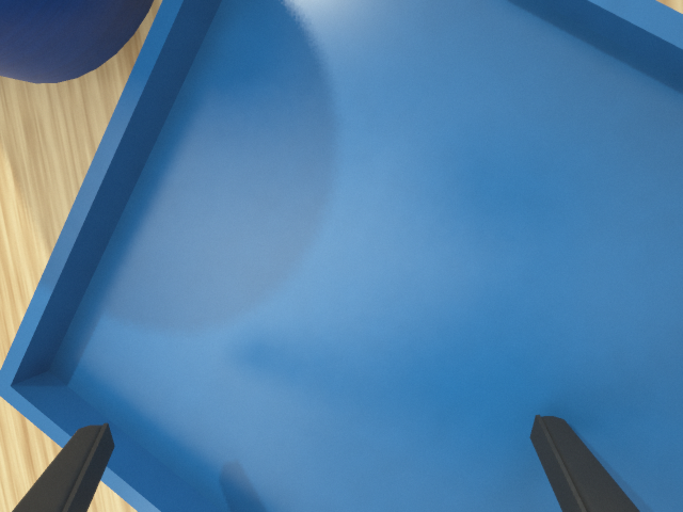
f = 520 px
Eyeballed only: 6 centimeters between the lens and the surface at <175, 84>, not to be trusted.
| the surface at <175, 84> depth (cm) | 13 |
